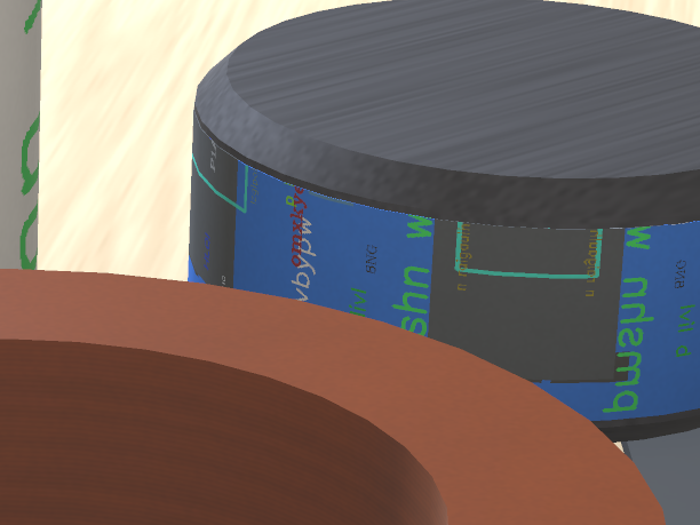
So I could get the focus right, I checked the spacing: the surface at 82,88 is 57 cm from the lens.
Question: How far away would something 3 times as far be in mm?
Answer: 1710

